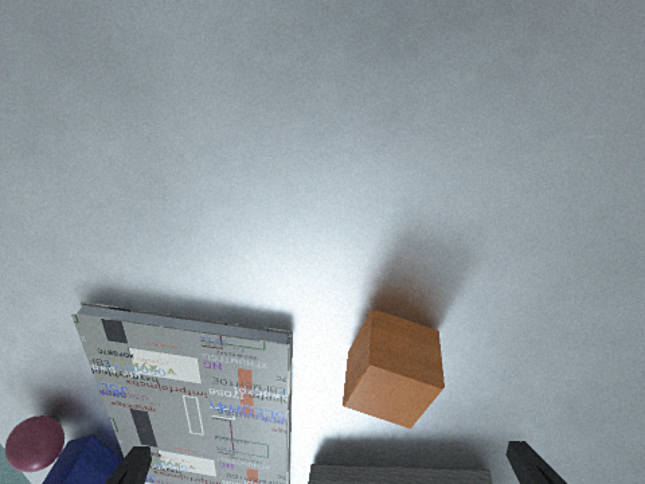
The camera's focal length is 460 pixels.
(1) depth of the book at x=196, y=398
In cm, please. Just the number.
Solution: 32
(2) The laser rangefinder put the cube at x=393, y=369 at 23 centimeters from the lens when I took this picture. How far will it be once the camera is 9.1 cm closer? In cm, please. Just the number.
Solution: 13.9
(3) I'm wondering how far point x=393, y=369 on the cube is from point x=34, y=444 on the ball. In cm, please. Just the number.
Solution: 29.9
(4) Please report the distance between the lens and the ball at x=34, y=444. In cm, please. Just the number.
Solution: 34.9
